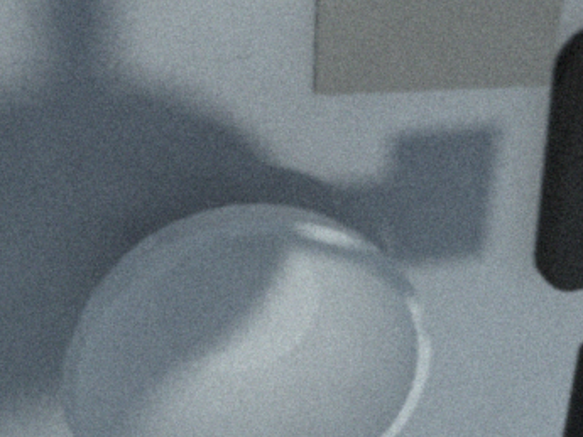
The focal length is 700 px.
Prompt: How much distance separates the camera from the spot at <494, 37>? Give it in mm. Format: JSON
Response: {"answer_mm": 158}

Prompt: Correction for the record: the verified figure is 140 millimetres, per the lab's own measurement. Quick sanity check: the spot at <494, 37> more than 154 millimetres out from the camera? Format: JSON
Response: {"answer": false}

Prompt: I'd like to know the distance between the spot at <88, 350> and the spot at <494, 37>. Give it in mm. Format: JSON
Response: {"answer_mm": 102}

